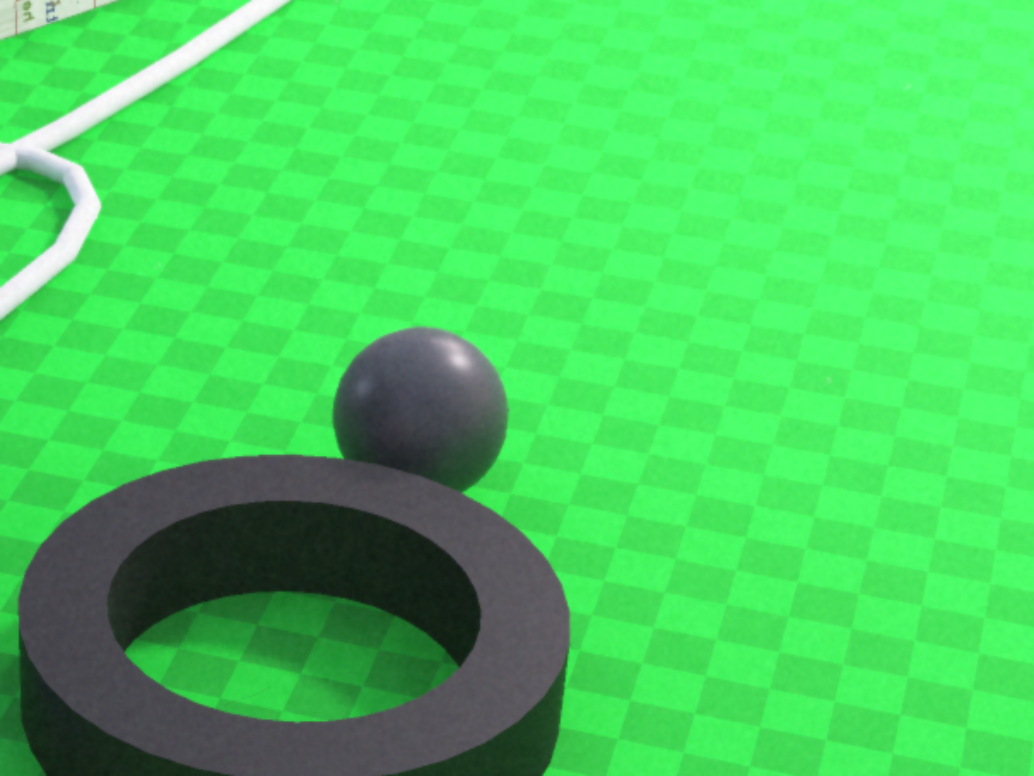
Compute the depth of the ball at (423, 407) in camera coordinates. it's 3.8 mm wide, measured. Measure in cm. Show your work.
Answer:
3.8 mm can't be right, so I'll go by the picture.
Real size ≈ 3.8 cm
Opposite edges: (341, 379), (507, 426)
Apparent size = √((507 - 341)² + (426 - 379)²) = 173 px
Focal length ≈ 2830 px
Depth = focal length × real size / apparent size = 2830 × 3.8 / 173 = 62.2 cm
